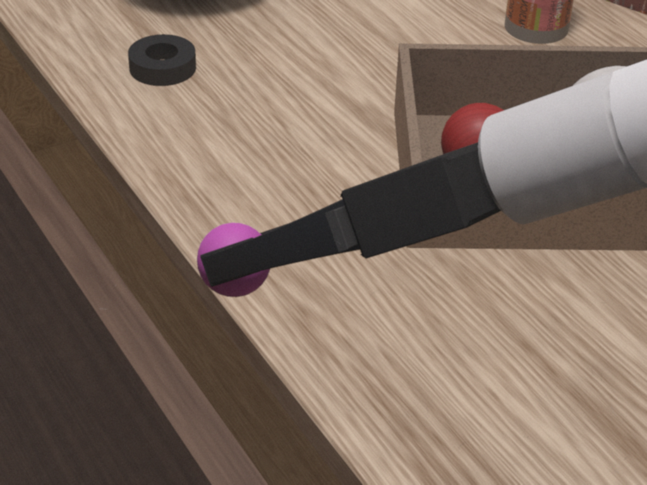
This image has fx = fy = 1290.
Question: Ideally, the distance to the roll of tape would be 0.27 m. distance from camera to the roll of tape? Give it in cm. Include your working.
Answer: Physical span ≈ 6.4 cm
Opposite edges: (129, 62), (195, 57)
Apparent span = sqrt((195 - 129)^2 + (62 - 57)^2) = 66 px
Depth = focal length * physical span / apparent span = 1290 * 6.4 / 66 = 125.1 cm
